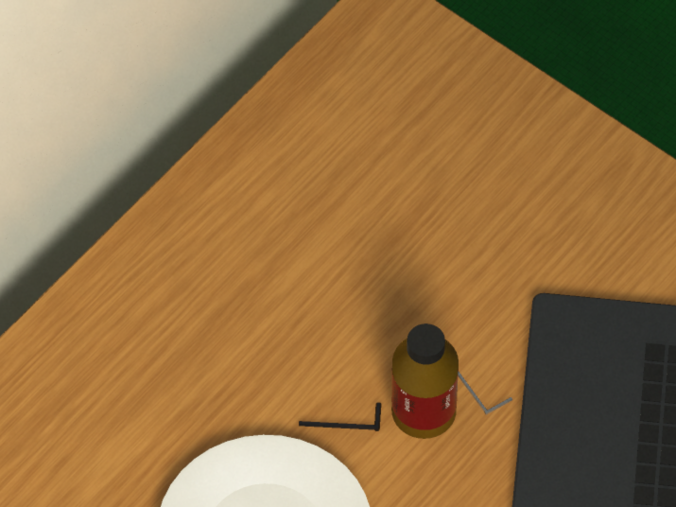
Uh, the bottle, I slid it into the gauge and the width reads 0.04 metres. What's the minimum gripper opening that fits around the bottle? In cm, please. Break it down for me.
Physical span = 4.0 cm, as given
No estimate is needed, so the answer is 4.0 cm.
